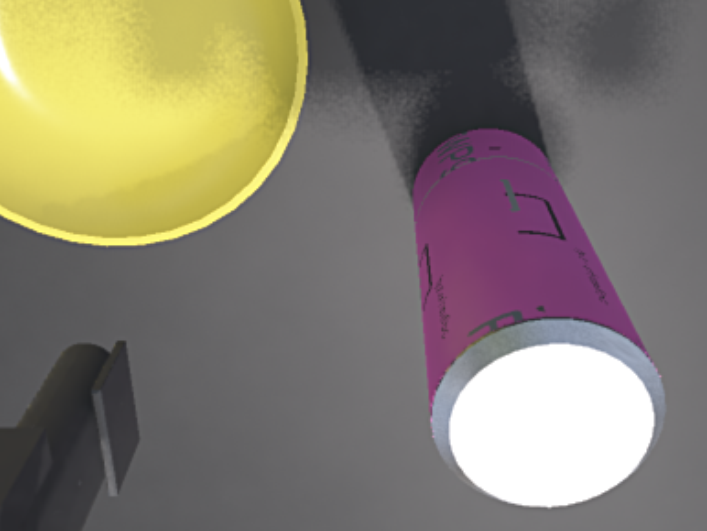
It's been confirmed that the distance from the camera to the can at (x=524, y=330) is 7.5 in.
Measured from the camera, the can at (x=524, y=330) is 7.5 in away.
